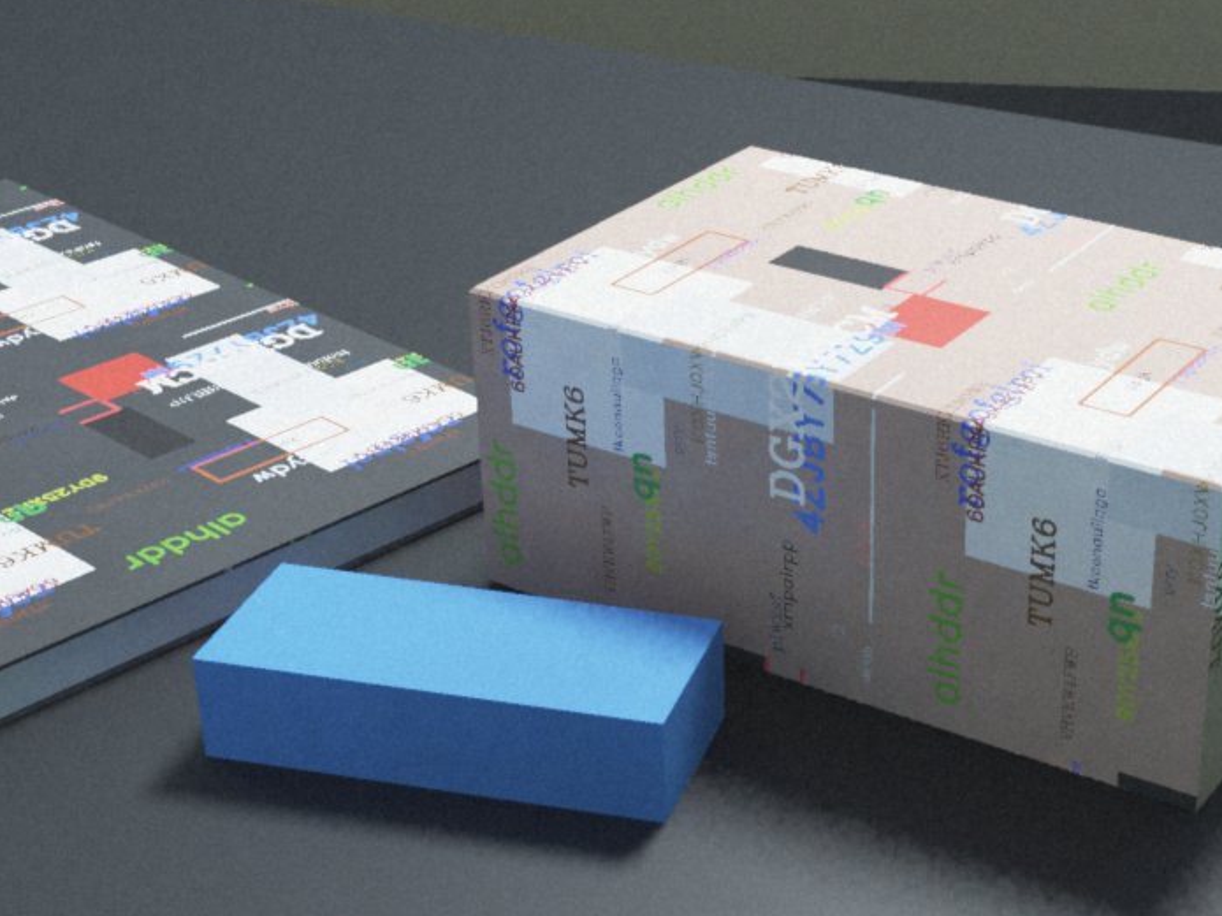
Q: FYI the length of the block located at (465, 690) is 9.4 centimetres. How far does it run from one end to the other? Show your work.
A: True span ≈ 9.4 cm (given)
No estimate is needed, so the answer is 9.4 cm.
